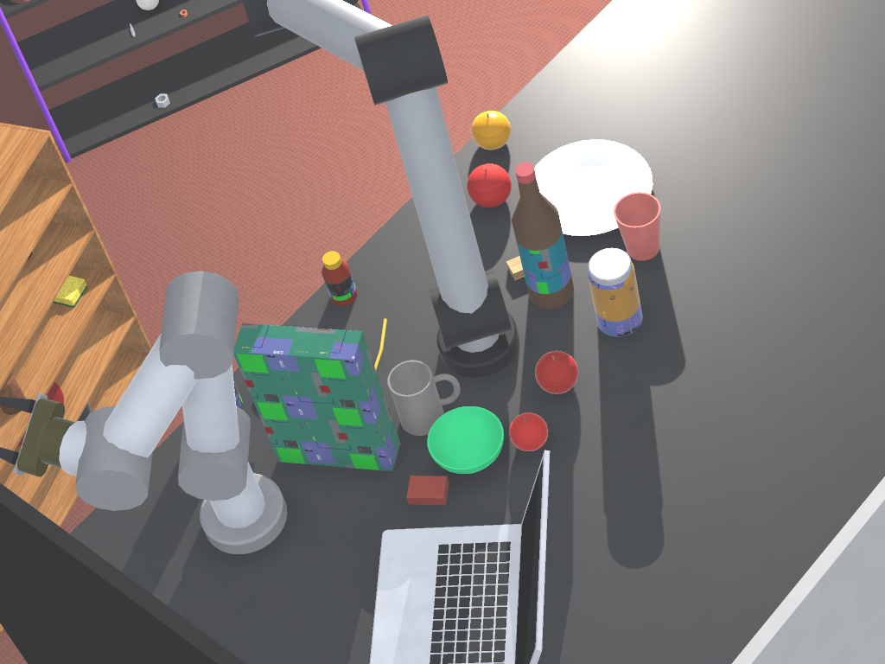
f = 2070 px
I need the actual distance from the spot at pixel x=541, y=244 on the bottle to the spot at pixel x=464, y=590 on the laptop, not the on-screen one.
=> 0.58 metres.
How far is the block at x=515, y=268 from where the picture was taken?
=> 3.48 metres.
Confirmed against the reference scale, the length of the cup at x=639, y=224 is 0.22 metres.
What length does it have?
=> 0.22 metres.
